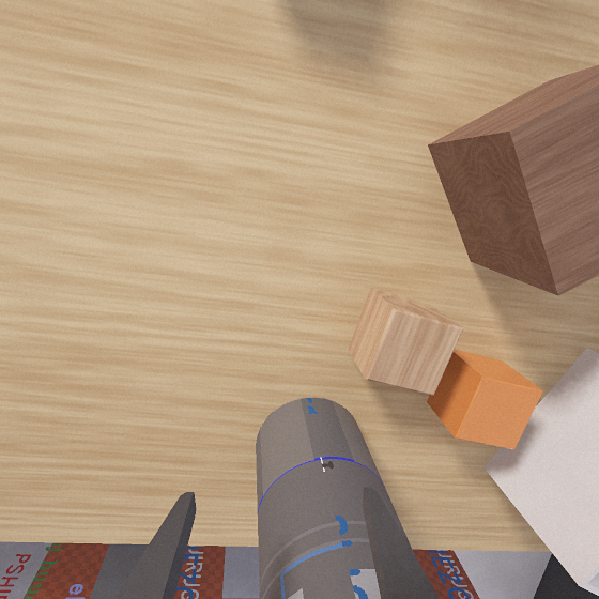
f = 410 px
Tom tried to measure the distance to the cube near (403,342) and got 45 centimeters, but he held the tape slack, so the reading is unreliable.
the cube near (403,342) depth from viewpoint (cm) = 16.3
